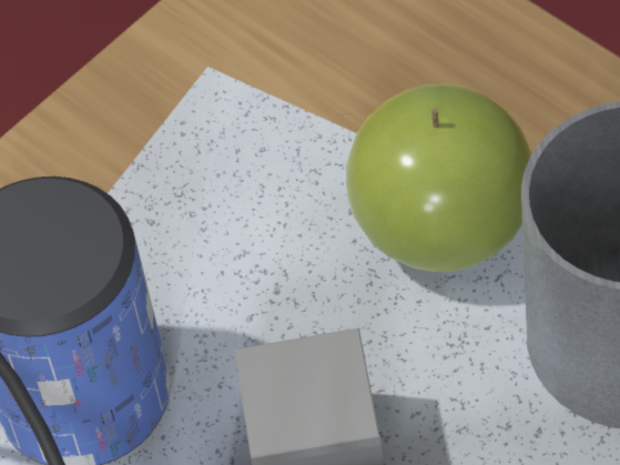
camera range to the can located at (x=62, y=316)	38 inches.
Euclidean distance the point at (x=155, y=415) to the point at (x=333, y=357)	3 inches.
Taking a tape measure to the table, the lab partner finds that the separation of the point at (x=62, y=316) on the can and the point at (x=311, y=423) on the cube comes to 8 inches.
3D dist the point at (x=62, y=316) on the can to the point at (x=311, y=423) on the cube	8 inches.
